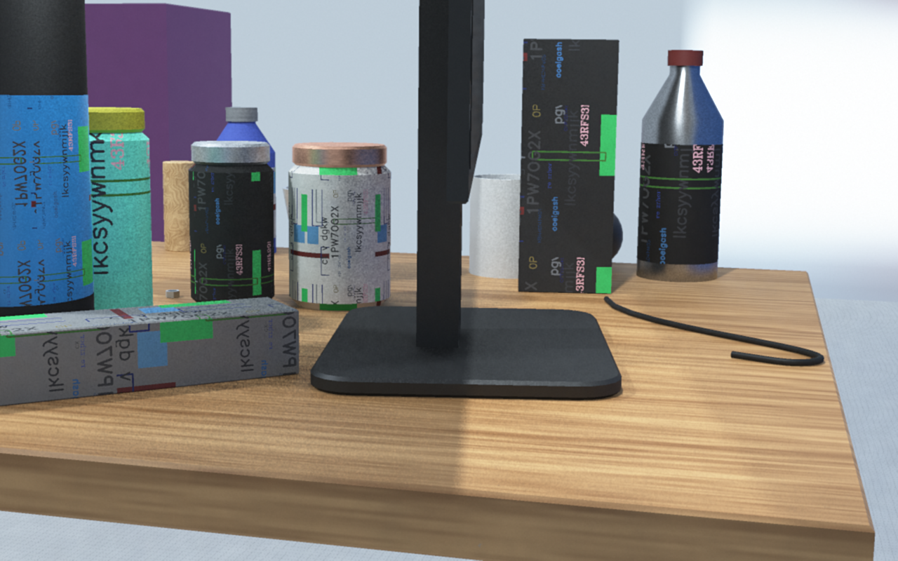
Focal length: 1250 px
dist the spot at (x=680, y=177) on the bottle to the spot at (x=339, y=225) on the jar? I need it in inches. 12.5
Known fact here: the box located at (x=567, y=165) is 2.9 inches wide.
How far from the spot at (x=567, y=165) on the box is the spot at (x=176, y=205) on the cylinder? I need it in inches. 16.6
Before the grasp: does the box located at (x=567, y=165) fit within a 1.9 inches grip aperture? No
